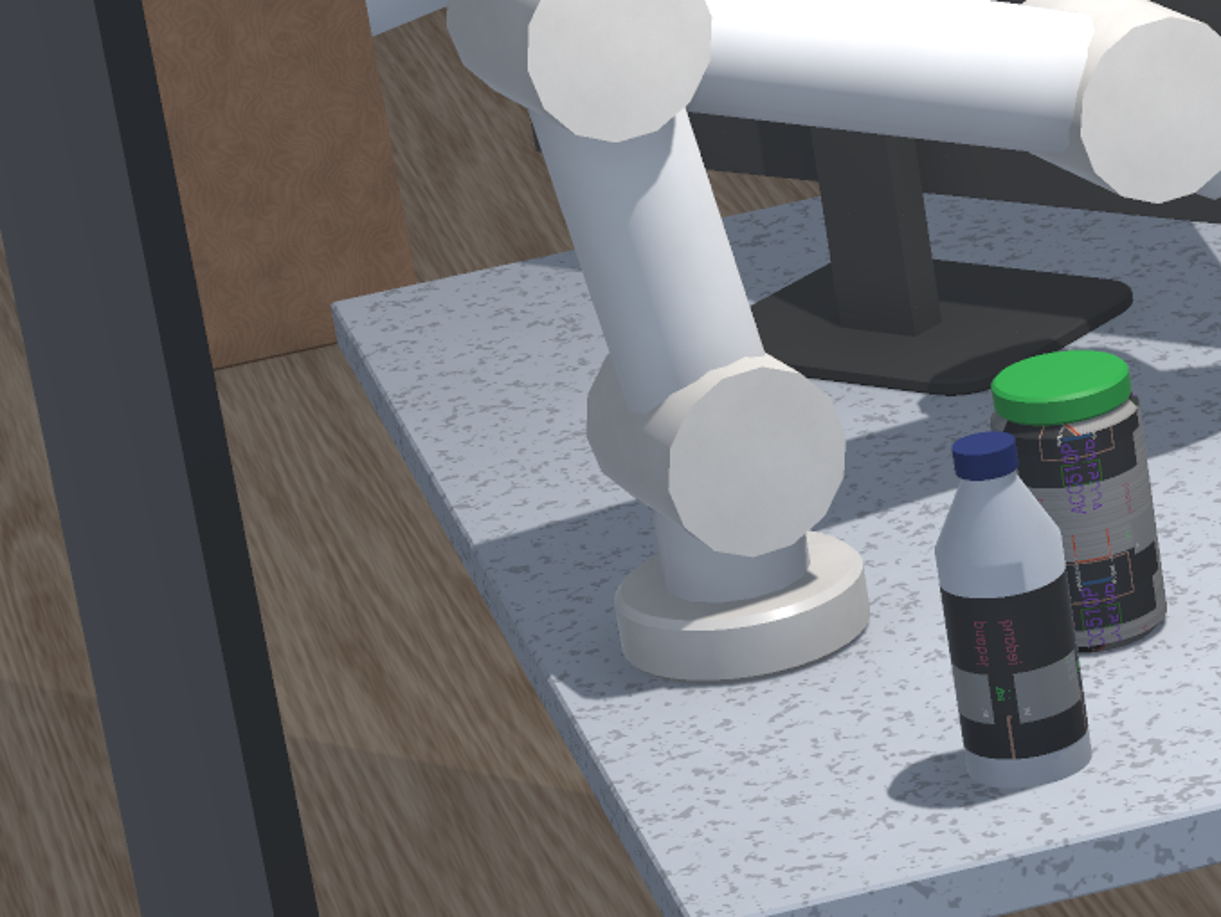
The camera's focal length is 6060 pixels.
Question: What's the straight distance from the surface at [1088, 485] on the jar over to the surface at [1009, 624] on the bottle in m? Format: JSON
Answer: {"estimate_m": 0.16}

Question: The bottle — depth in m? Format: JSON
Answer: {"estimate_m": 2.84}

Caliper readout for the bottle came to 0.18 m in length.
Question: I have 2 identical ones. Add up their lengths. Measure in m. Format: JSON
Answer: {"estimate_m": 0.36}

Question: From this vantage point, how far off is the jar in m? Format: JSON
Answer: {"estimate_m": 3.14}

